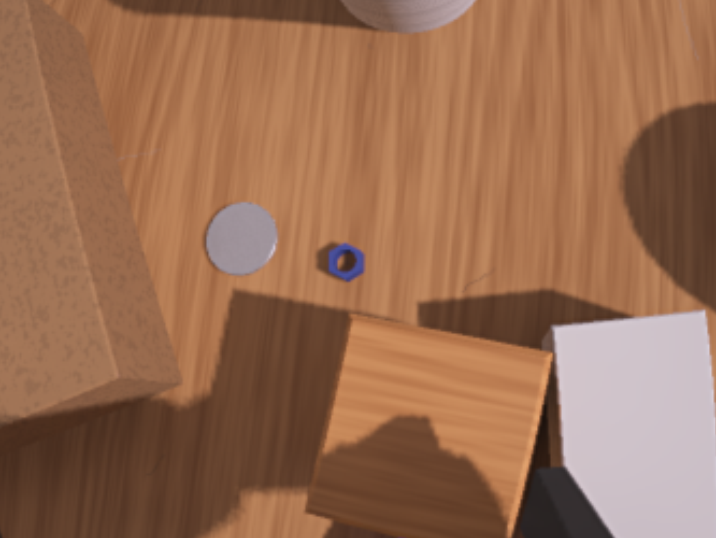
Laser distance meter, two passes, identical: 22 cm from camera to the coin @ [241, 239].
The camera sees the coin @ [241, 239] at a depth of 22 cm.
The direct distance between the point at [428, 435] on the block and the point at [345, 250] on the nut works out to 8 cm.
